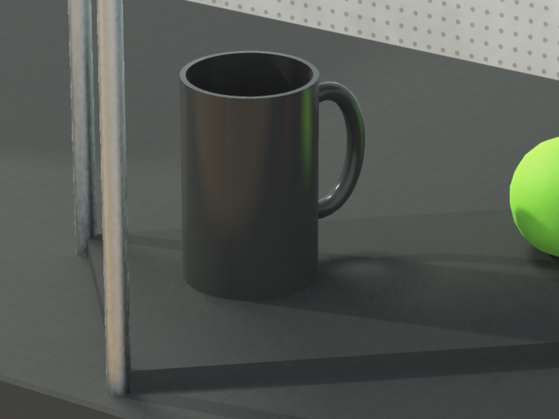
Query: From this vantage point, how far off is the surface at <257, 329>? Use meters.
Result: 1.49
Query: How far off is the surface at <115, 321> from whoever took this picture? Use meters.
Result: 1.43
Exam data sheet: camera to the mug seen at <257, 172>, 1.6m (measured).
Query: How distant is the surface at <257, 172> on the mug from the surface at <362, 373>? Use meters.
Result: 0.13
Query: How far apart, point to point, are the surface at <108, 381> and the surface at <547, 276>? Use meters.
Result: 0.27
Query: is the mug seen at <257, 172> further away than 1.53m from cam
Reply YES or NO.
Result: YES
